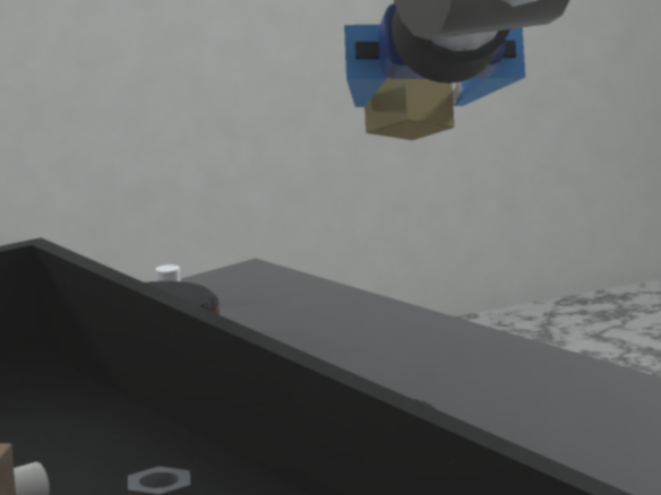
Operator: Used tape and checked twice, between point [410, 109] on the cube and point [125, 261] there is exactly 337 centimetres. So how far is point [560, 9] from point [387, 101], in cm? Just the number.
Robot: 35
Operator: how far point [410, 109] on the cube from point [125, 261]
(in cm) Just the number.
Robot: 337
